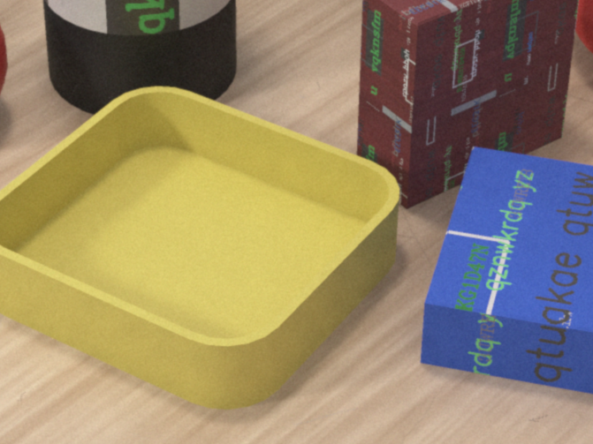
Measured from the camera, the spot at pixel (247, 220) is 27.5 in away.
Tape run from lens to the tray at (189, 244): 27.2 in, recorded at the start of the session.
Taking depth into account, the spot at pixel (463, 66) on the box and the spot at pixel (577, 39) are 5.2 in apart.
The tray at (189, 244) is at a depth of 27.2 in.
